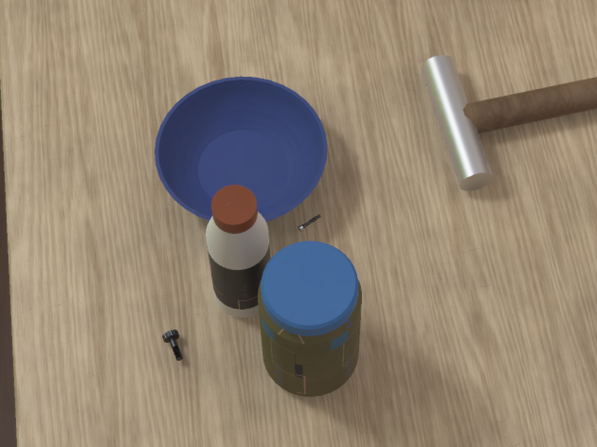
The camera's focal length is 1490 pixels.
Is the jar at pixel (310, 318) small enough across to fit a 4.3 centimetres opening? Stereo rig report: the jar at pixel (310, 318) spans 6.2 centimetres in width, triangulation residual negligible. Nope
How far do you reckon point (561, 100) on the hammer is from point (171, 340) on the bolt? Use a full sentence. As the crow flies, point (561, 100) on the hammer to point (171, 340) on the bolt is 33.2 centimetres.
